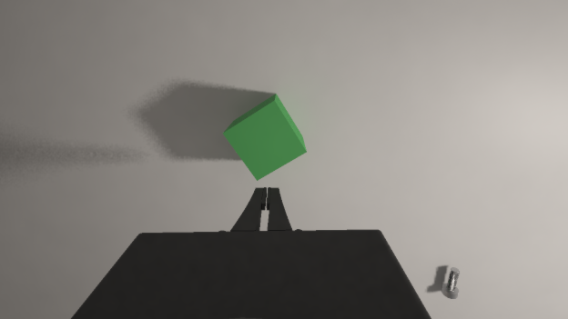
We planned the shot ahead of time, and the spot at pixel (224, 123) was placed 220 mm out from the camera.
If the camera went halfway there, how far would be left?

110 mm

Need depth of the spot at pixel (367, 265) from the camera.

94 mm

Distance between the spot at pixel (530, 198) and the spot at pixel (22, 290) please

521 mm

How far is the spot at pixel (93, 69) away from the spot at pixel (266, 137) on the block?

148 mm

